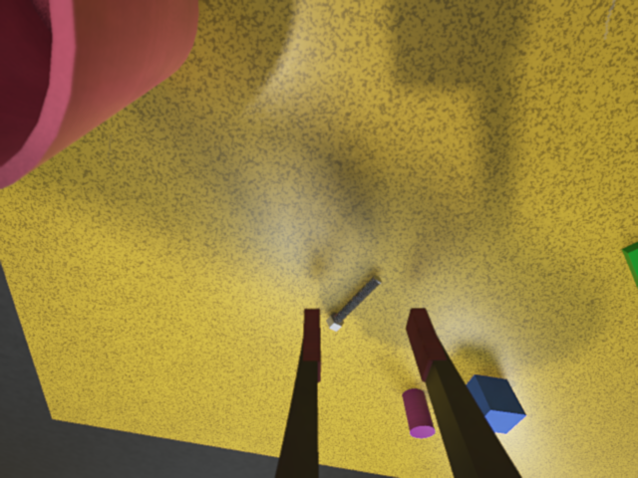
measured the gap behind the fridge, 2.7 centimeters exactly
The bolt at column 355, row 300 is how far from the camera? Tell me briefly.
The bolt at column 355, row 300 sits about 17.5 centimeters away.
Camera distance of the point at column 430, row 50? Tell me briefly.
It's 11.4 centimeters away.
